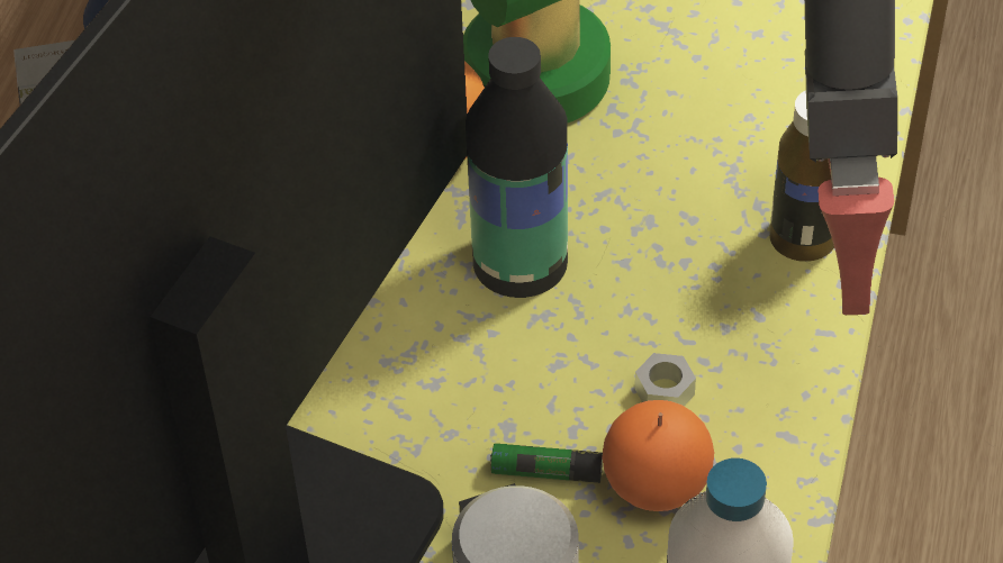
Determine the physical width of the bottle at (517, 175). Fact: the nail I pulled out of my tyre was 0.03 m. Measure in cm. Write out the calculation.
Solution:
Depth ~ 132.9 cm
Endpoints: (468, 167), (567, 167)
Span in pixels = 567 - 468 = 99 px
Focal length ~ 2220 px
Actual span = depth * span in pixels / focal length = 132.9 * 99 / 2220 = 5.9 cm
